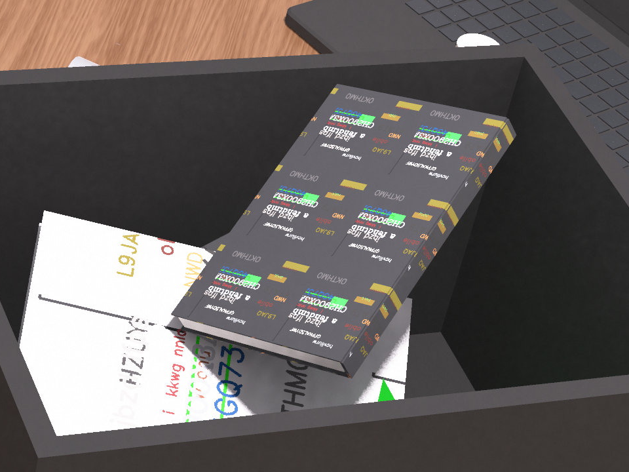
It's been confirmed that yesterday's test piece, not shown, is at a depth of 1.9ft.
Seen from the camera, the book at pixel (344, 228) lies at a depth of 4.8ft.
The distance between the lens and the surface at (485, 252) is 5.5ft.
